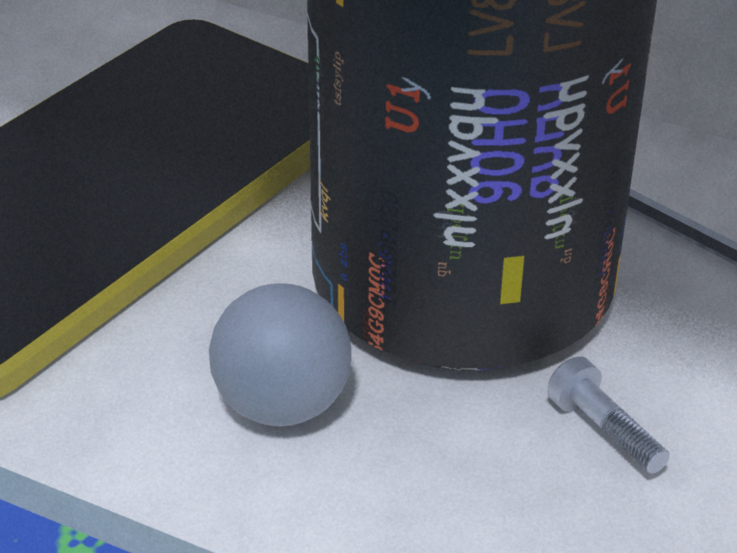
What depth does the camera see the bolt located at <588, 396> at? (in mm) 320
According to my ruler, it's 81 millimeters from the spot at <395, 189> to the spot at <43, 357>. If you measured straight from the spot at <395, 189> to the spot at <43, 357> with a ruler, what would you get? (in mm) 81
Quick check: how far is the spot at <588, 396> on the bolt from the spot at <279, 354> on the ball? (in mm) 61
